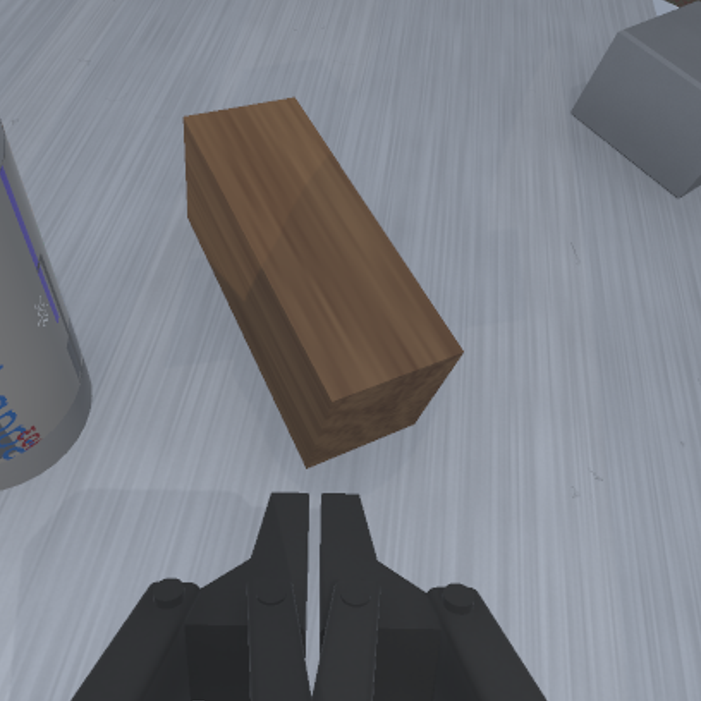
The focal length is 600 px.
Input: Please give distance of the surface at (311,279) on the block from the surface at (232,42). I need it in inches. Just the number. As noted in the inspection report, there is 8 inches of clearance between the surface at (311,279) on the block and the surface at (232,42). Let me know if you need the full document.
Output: 8
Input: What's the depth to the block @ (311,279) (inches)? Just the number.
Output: 6.9
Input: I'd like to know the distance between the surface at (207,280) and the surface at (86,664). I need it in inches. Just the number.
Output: 5.2
